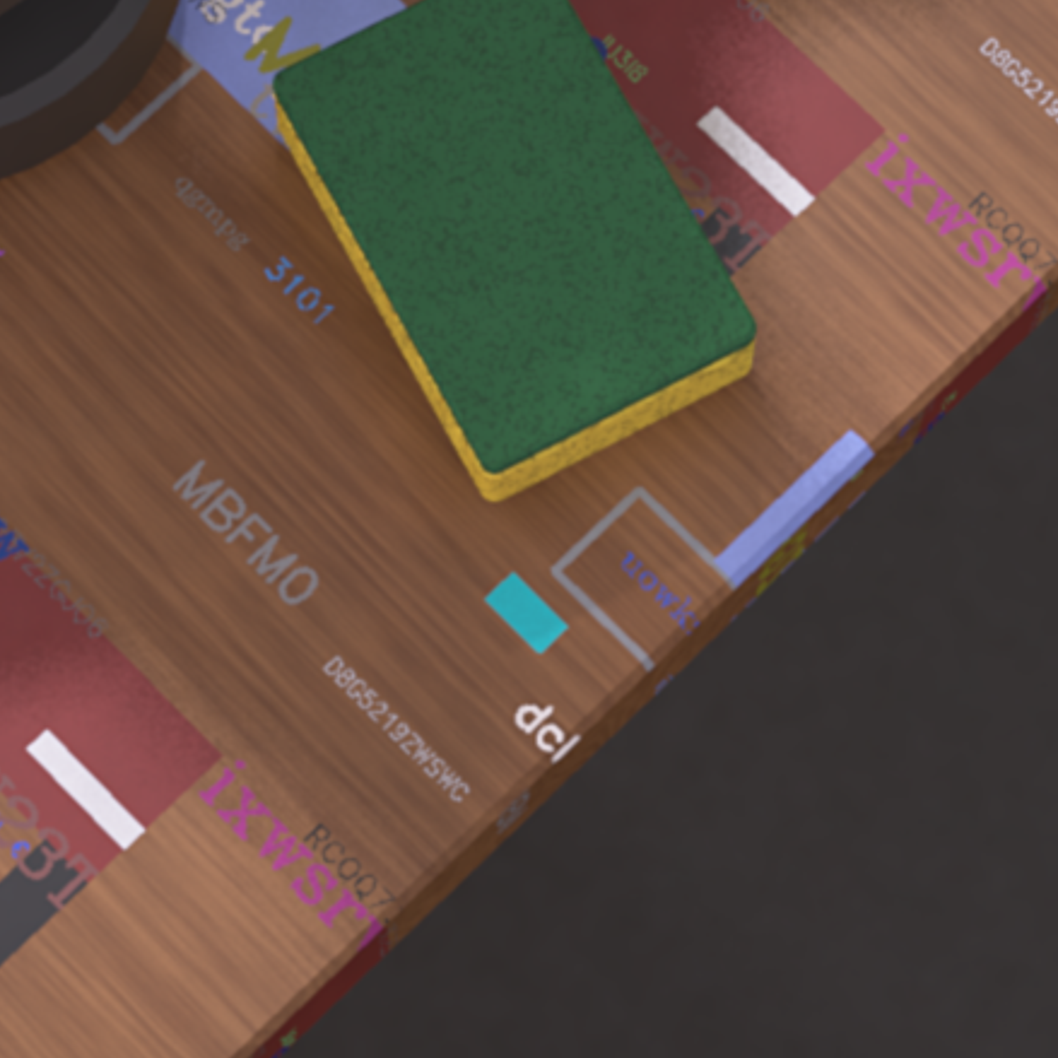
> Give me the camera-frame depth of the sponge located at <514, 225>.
0.942m
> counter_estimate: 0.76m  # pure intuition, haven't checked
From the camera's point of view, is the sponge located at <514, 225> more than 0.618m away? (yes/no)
yes
